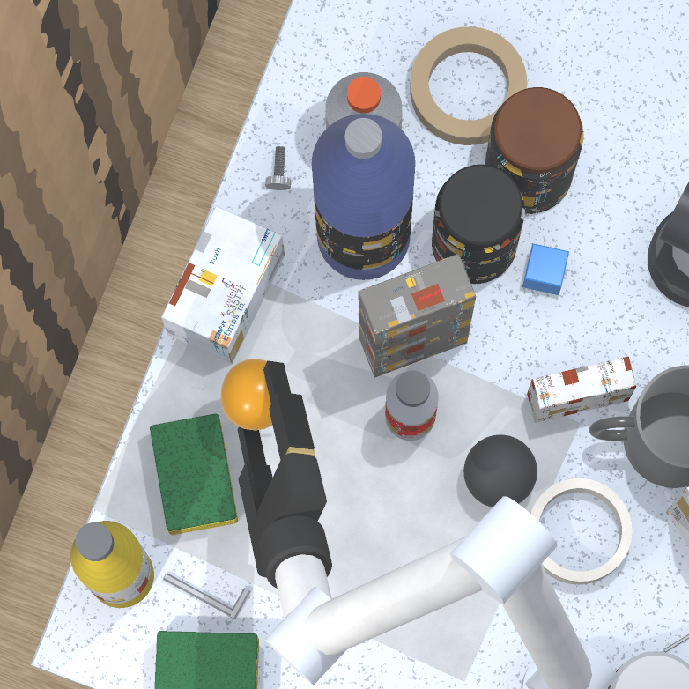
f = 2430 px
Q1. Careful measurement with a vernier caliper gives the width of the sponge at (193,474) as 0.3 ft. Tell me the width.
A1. 0.3 ft

